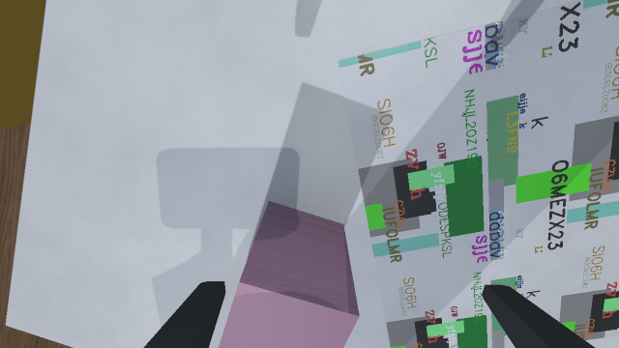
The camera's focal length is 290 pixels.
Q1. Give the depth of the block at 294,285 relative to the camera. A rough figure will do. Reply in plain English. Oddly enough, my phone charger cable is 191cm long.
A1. Depth: 11cm.

